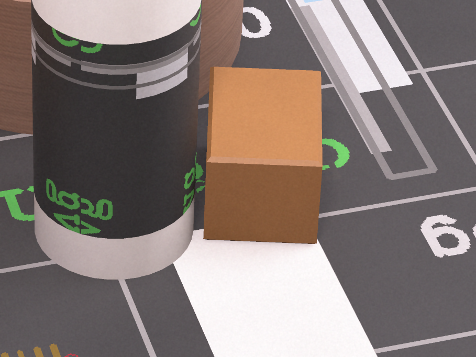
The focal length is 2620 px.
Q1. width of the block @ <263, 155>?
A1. 32 mm

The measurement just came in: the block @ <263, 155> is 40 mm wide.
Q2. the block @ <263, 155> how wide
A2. 40 mm

